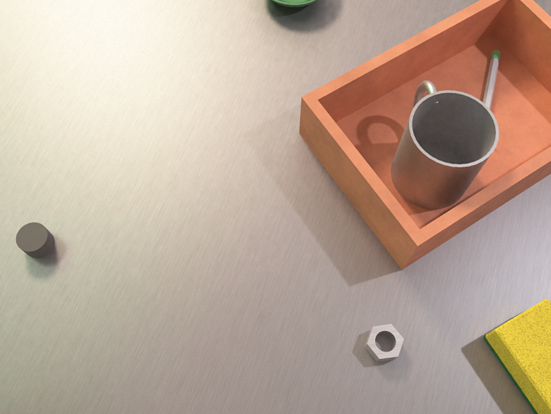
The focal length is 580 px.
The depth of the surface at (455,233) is 62 centimeters.
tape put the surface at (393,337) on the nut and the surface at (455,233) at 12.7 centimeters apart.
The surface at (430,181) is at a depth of 56 centimeters.
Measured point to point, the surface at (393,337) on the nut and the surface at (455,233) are 12.7 centimeters apart.
